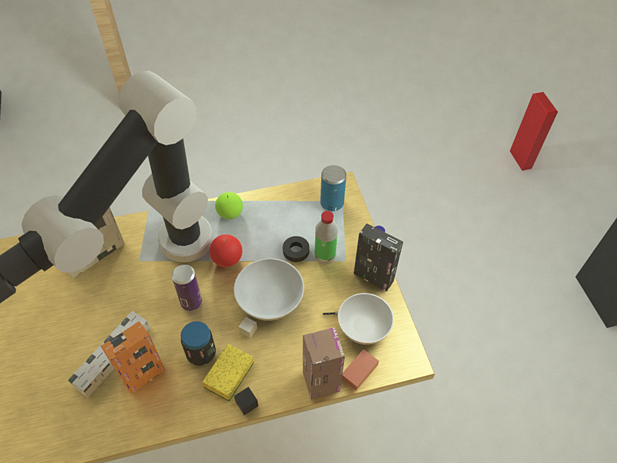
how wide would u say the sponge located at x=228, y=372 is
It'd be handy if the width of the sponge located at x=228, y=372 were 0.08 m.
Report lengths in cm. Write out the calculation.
Distance from the camera ≈ 133.4 cm
Edge pixels: (214, 363), (242, 380)
Size in pixels = √((242 - 214)² + (380 - 363)²) = 33 px
Focal length ≈ 600 px
True size = distance from the camera · size in pixels / focal length = 133.4 · 33 / 600 = 7.3 cm
